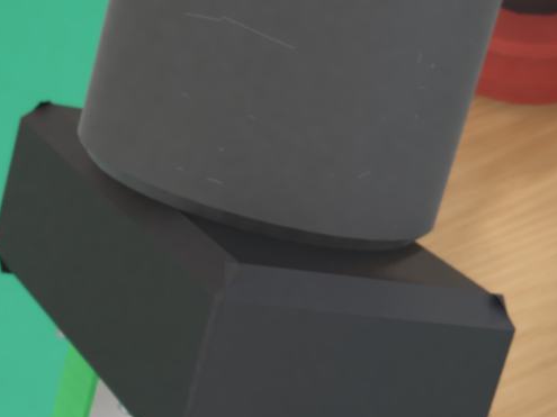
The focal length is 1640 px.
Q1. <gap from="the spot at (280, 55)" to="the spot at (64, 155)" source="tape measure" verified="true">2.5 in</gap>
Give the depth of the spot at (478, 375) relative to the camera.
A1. It's 11 in away.

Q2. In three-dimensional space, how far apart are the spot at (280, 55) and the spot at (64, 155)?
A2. You said it's 2.5 in.

